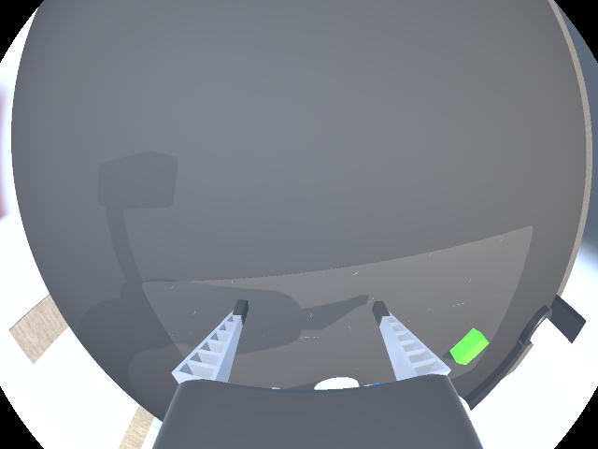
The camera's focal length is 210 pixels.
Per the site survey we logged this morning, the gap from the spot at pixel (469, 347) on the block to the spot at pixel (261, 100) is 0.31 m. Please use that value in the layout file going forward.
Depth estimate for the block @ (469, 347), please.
Around 0.158 m
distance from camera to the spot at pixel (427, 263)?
Around 0.139 m
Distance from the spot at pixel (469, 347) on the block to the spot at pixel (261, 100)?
0.31 m
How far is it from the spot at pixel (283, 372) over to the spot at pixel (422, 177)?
Around 0.221 m
